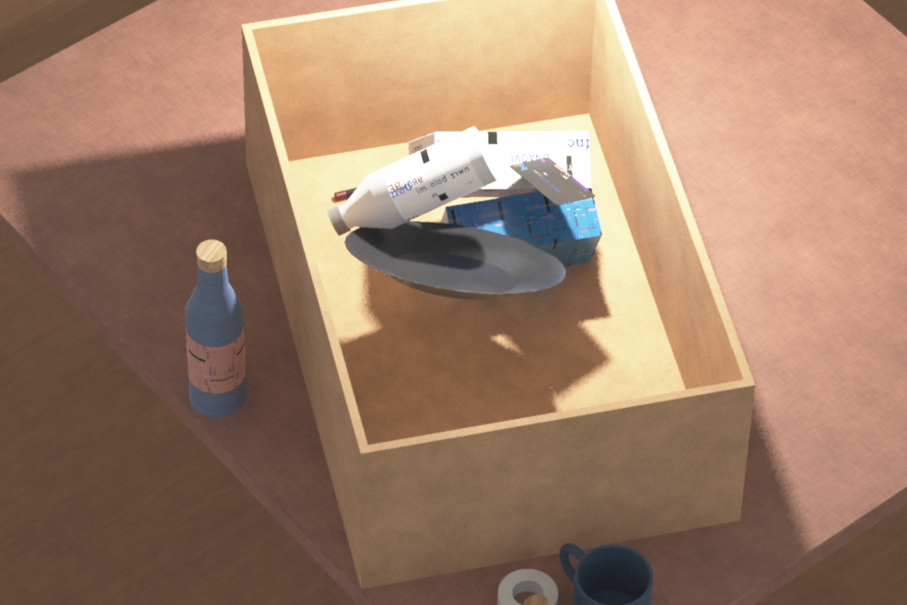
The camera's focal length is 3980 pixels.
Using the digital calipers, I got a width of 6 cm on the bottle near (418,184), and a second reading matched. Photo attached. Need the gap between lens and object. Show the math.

True span = 6.0 cm (your figure)
Opposite edges: (398, 161), (422, 214)
Span in the image = √((422 − 398)² + (214 − 161)²) = 58 px
Distance from the camera = focal length × true span ÷ span in the image = 3980 × 6.0 ÷ 58 = 411.7 cm
